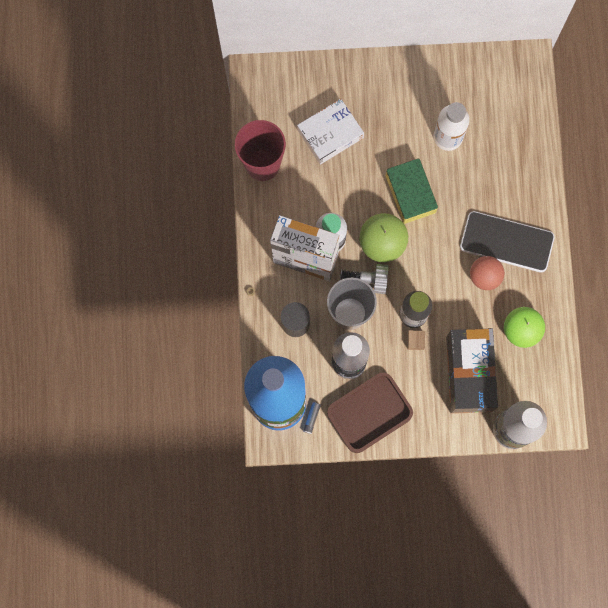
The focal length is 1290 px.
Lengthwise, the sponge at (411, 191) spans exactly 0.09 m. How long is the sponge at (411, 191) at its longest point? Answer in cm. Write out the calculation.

Actual size ~ 9.0 cm (as stated)
Answer: 9.0 cm
